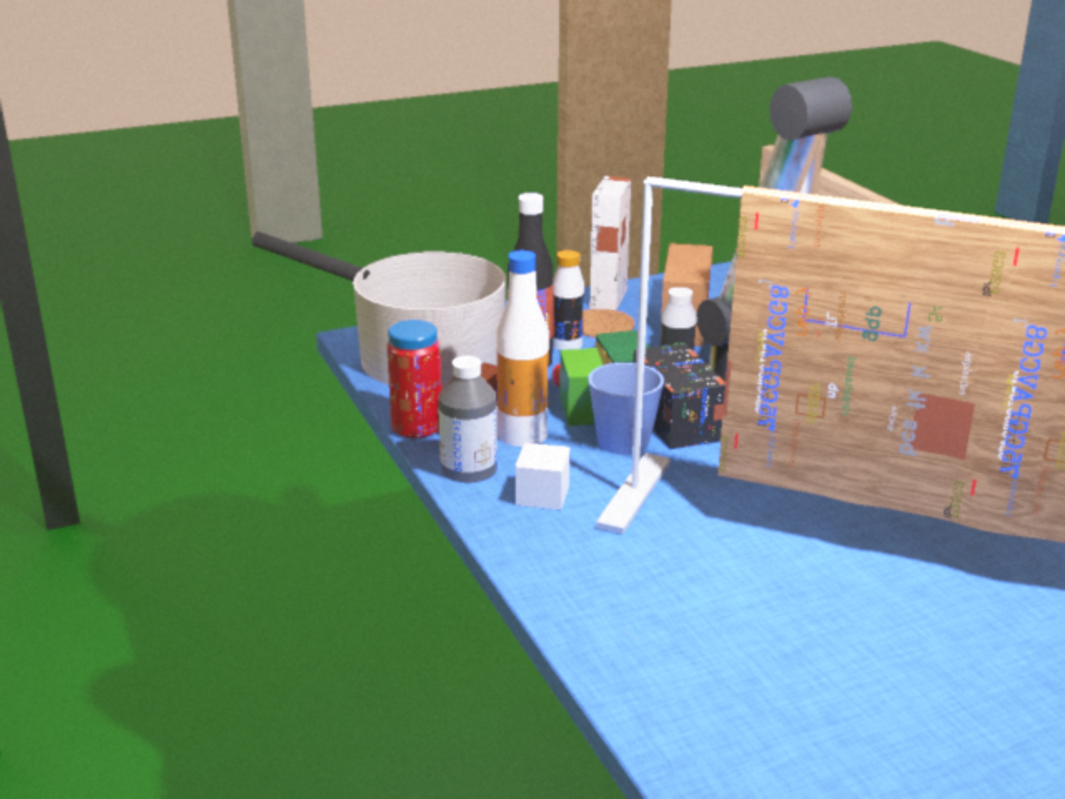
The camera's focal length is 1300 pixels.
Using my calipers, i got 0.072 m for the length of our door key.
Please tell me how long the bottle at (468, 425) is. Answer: around 0.14 m
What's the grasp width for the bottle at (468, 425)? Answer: around 0.06 m
